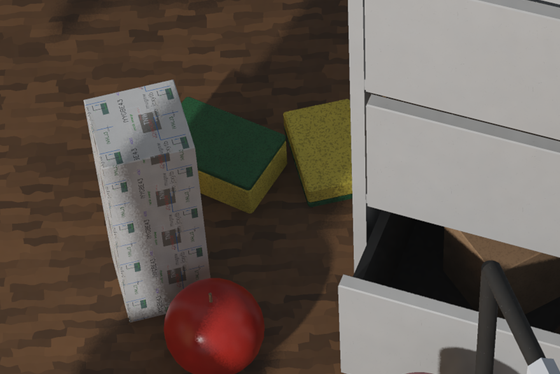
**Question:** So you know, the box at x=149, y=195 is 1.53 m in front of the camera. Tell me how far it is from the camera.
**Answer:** 1.53 m

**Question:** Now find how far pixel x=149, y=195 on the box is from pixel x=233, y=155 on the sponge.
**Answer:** 0.19 m

